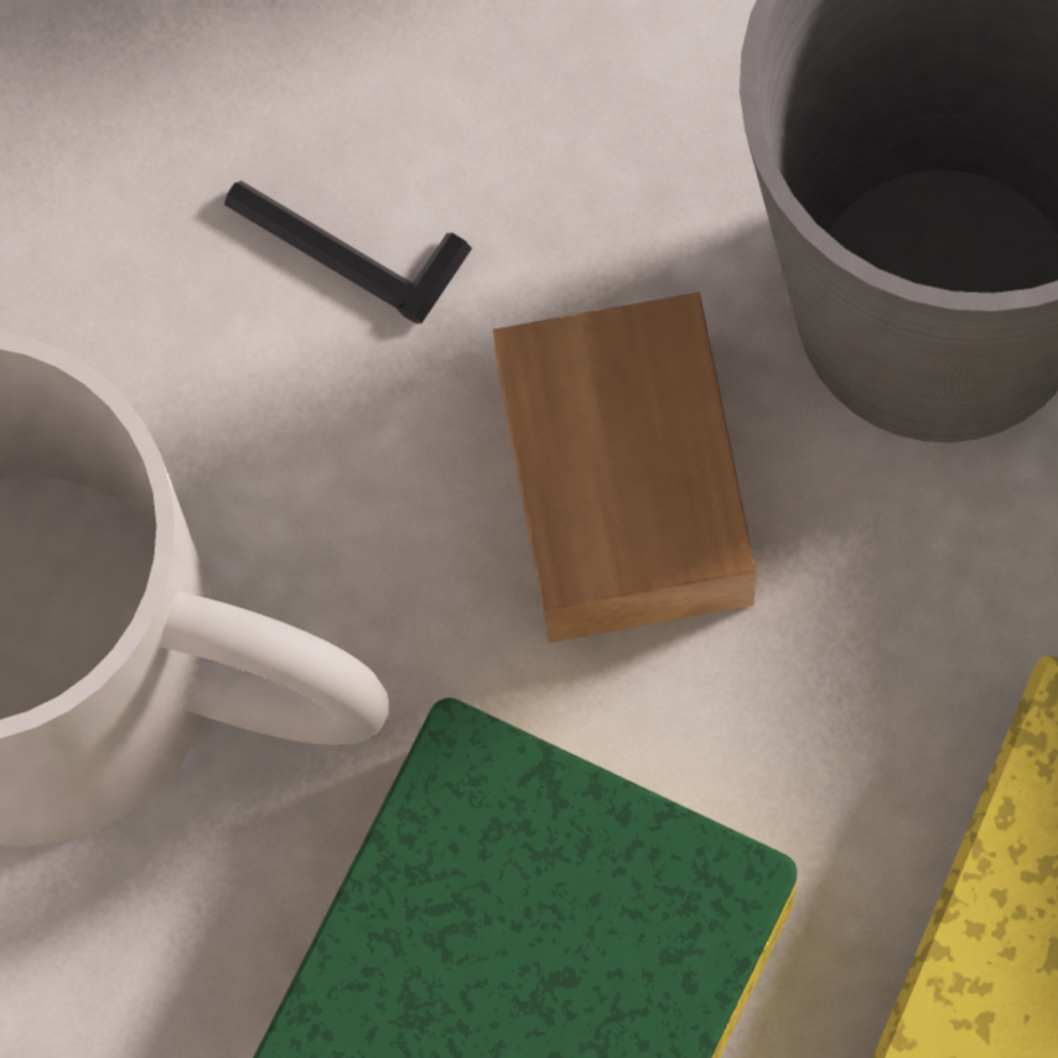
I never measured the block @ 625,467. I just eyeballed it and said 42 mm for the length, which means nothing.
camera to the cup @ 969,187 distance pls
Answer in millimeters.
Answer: 879 mm
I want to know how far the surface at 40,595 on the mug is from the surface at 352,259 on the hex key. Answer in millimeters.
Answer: 85 mm
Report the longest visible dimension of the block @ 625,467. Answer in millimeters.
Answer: 57 mm
